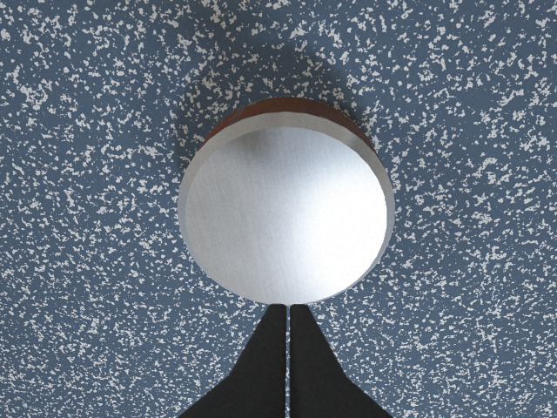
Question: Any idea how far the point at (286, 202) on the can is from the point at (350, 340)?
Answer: About 0.113 m apart.

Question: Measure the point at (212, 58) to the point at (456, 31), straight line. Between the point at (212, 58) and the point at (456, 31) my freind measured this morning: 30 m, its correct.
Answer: It looks closer to 0.095 m, so I'd double-check that 30 m.

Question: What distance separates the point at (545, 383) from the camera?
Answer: The depth is 0.238 m.

